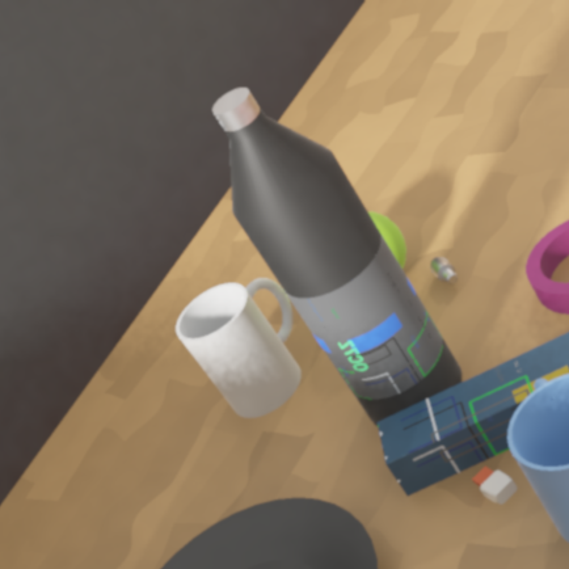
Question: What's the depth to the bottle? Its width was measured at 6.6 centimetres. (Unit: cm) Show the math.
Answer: Actual span = 6.6 cm, as given
Edge pixels: (277, 277), (373, 220)
Span in pixels = √((373 - 277)² + (277 - 220)²) = 112 px
Focal length ≈ 1340 px
Depth = focal length × actual span / span in pixels = 1340 × 6.6 / 112 = 79.0 cm
